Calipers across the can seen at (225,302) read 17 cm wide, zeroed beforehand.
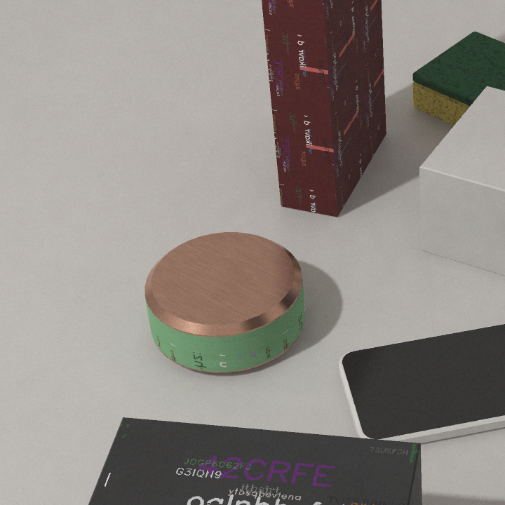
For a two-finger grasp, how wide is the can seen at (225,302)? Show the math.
Actual size = 17.0 cm (as stated)
There's nothing to calculate: the width is 17.0 cm.
